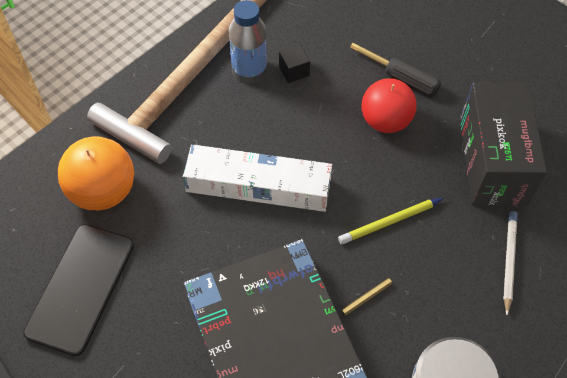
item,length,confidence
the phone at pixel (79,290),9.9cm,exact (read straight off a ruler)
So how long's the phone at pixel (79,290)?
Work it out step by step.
Actual size = 9.9 cm (your figure)
Answer: 9.9 cm
